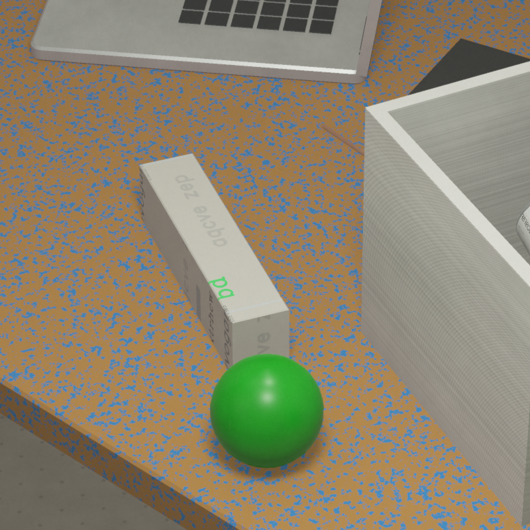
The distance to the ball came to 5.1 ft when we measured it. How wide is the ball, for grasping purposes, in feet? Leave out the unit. 0.2
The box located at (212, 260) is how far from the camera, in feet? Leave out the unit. 5.5
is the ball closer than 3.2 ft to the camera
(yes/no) No
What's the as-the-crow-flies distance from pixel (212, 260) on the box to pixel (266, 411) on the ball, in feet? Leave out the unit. 0.5
